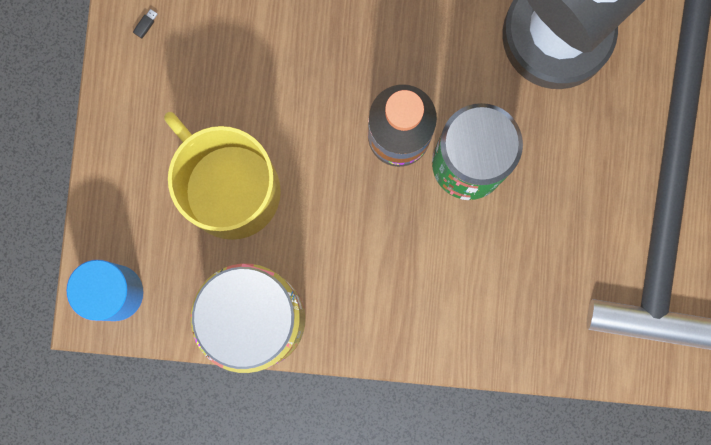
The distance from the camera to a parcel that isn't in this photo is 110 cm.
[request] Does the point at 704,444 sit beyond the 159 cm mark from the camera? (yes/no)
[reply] yes
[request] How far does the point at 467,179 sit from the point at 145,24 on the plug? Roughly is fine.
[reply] about 34 cm
